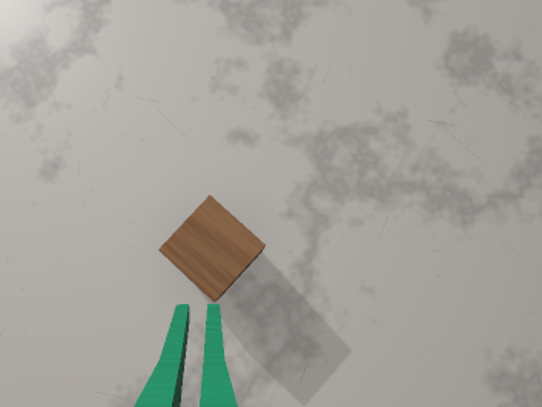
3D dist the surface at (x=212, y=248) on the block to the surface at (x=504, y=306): 21 centimetres.
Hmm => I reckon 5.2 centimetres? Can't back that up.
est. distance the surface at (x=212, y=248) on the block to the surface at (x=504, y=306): 21 centimetres.
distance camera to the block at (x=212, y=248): 23.5 centimetres.
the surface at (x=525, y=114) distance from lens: 32.3 centimetres.
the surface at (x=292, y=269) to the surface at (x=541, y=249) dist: 17.6 centimetres.
